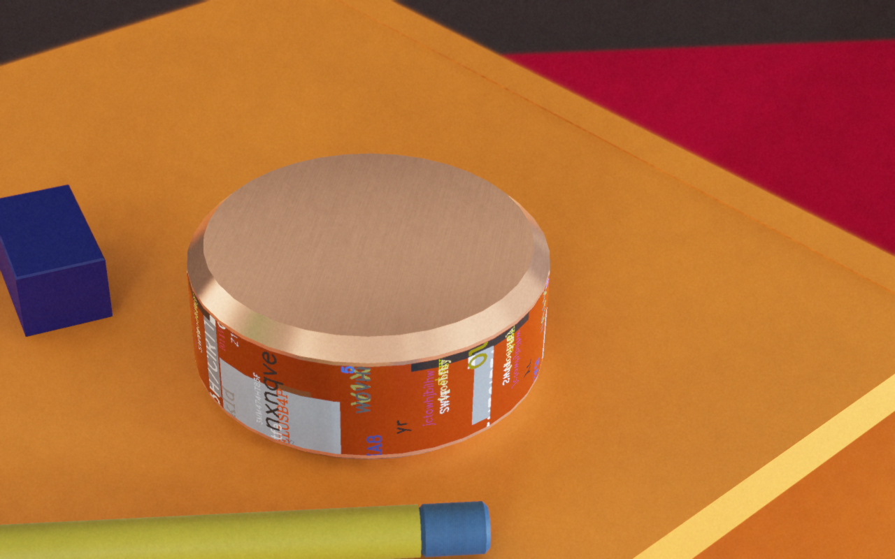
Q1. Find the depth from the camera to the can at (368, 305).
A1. 0.319 m.

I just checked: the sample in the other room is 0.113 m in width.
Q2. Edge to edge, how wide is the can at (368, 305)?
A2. 0.081 m.

